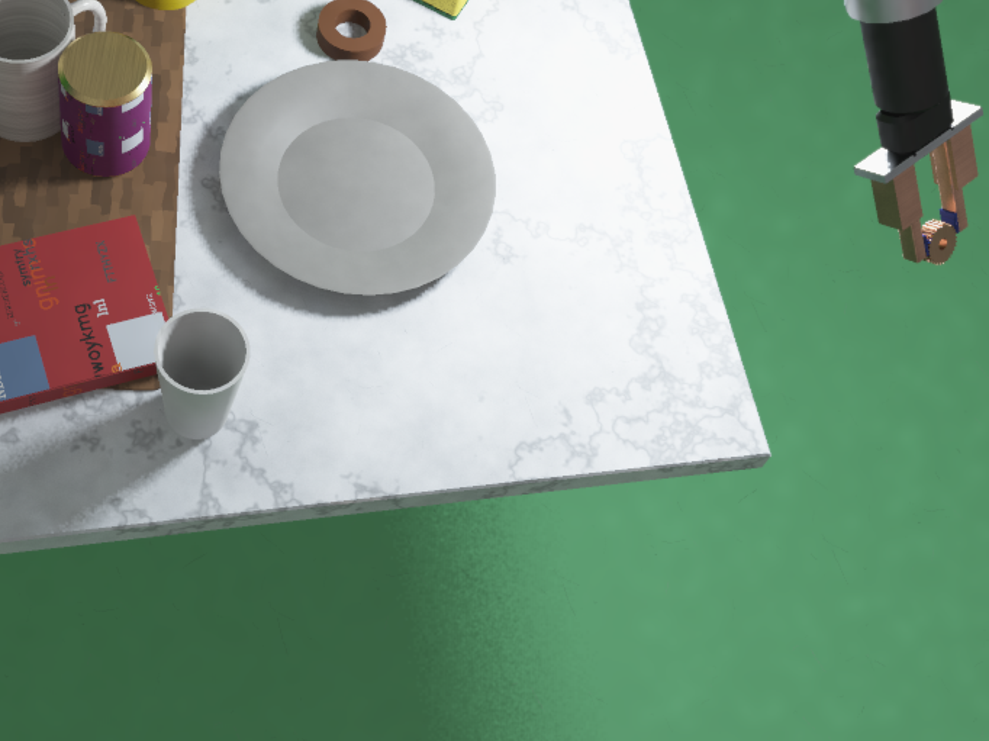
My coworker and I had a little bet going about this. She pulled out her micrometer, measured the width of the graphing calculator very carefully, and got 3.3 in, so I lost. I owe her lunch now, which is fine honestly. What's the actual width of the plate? approximately 9.2 in
